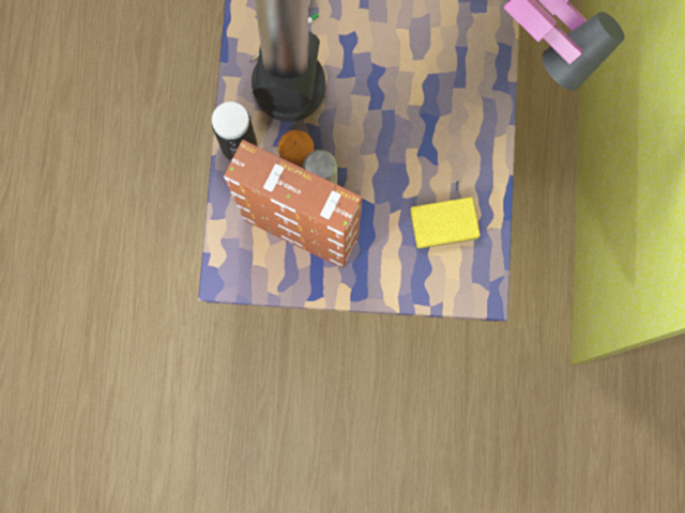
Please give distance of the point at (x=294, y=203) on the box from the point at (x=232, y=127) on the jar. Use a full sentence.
The distance from the point at (x=294, y=203) on the box to the point at (x=232, y=127) on the jar is 24 cm.
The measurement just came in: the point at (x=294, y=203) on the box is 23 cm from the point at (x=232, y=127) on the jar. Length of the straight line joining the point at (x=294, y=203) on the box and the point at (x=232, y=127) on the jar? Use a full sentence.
Measured point to point, the point at (x=294, y=203) on the box and the point at (x=232, y=127) on the jar are 23 cm apart.
